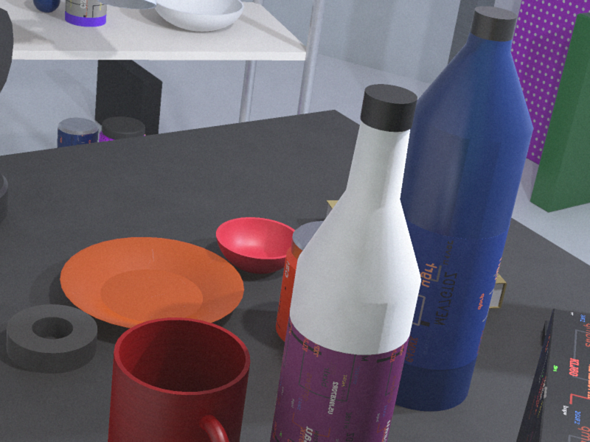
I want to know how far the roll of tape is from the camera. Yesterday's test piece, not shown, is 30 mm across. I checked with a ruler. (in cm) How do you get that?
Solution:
Physical size ≈ 6.8 cm
Endpoints: (7, 338), (96, 338)
Apparent size = 96 − 7 = 89 px
Focal length ≈ 1110 px
Distance = focal length × physical size ÷ apparent size = 1110 × 6.8 ÷ 89 = 84.8 cm
